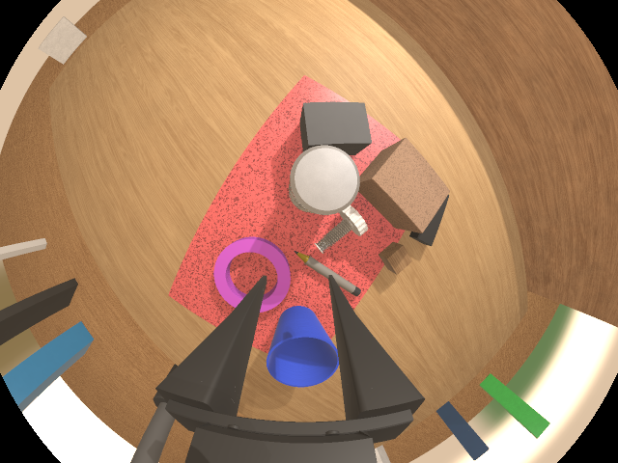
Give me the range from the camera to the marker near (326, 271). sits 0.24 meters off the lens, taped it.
0.24 meters
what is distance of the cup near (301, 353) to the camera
0.225 meters
